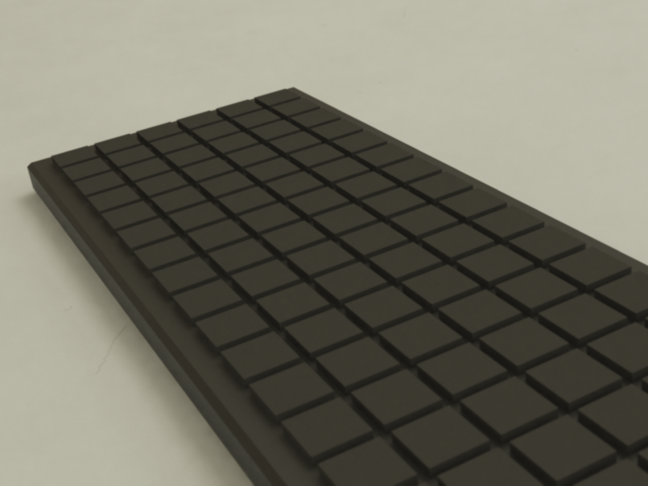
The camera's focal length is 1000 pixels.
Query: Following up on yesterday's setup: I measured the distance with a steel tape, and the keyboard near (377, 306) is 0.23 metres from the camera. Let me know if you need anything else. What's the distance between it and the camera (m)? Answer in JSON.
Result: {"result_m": 0.23}
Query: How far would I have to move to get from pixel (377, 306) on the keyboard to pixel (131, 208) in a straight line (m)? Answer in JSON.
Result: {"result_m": 0.101}
